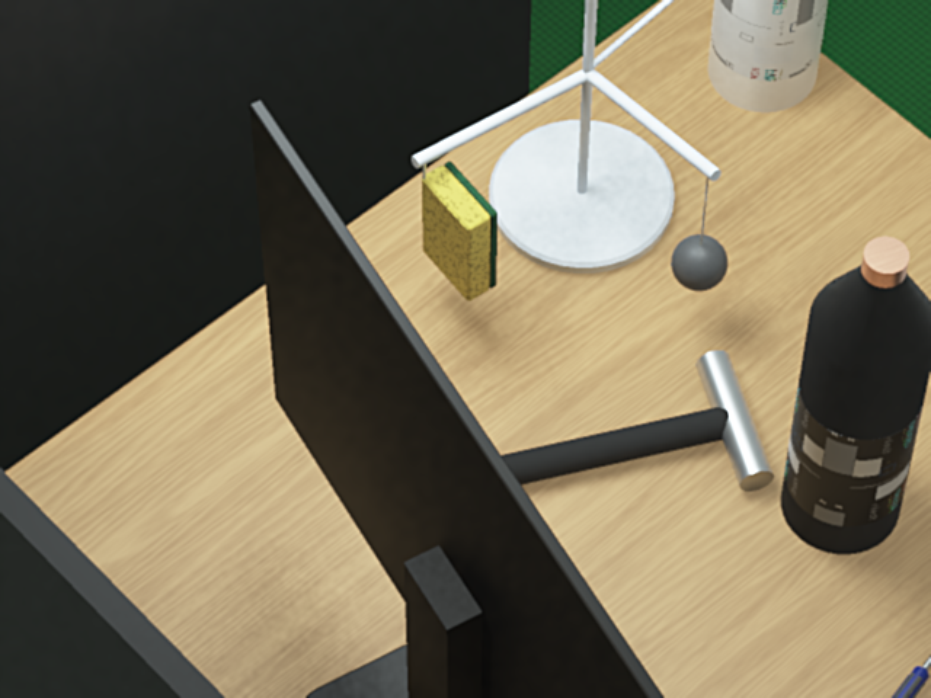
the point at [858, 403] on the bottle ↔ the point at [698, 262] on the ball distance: 0.24 m
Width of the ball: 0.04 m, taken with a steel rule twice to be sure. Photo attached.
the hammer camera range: 2.25 m
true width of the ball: 0.04 m
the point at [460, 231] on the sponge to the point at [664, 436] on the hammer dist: 0.2 m
